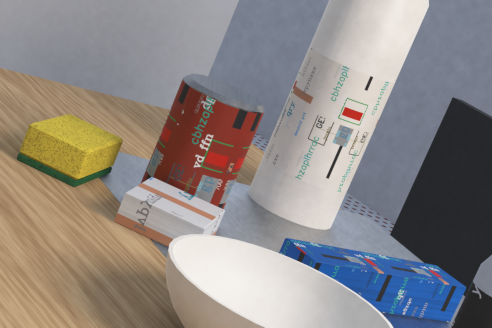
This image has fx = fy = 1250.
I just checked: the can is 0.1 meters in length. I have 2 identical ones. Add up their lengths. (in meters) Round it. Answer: 0.2 meters.
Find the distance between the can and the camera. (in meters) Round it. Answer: About 0.99 meters.
